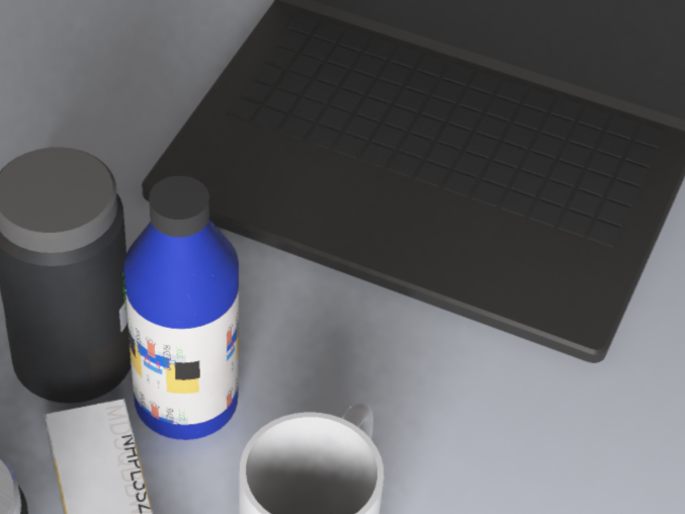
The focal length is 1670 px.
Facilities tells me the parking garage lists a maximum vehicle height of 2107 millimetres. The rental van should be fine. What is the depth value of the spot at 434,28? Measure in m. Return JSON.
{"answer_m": 1.13}

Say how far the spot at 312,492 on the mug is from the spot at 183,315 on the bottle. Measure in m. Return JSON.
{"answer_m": 0.116}

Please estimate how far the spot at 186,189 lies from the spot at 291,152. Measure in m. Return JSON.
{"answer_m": 0.246}

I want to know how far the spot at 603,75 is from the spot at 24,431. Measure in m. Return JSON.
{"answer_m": 0.444}

